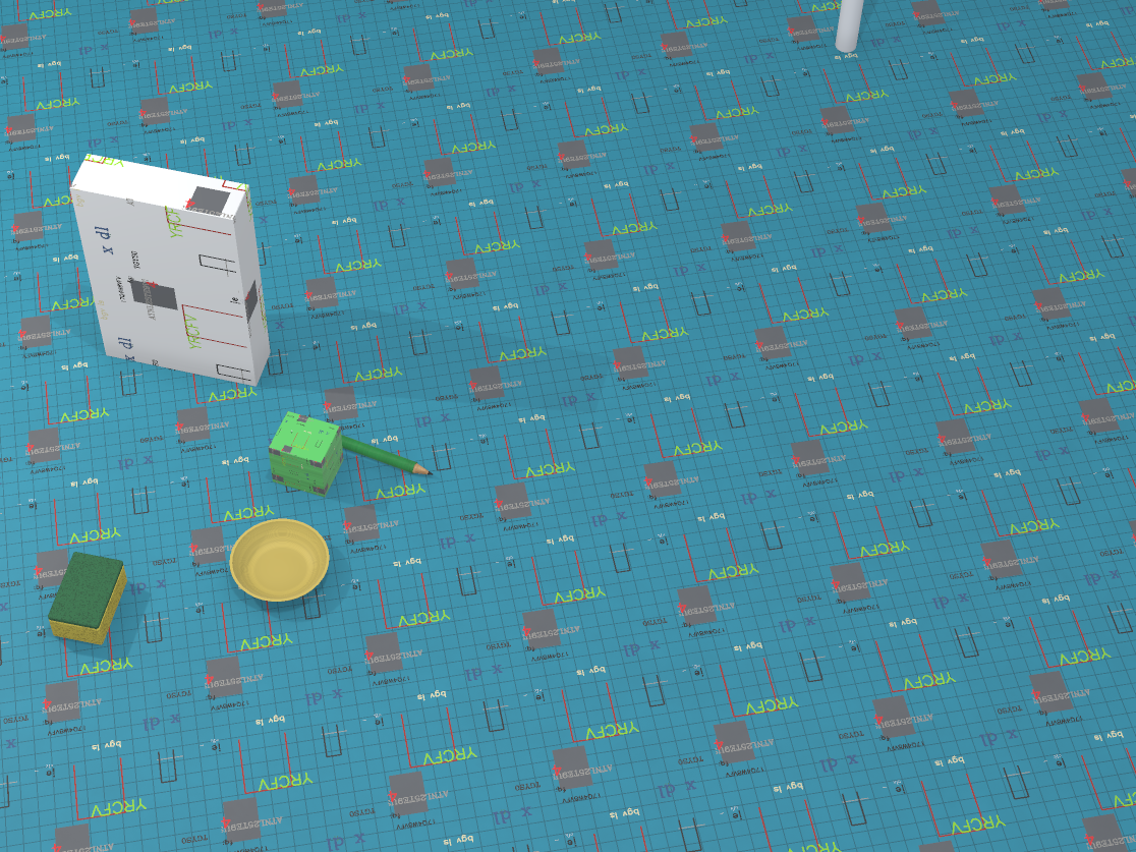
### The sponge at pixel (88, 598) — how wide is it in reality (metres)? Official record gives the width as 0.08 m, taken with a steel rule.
0.08 m

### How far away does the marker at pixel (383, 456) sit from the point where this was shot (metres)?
3.26 m

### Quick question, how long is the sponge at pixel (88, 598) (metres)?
0.12 m

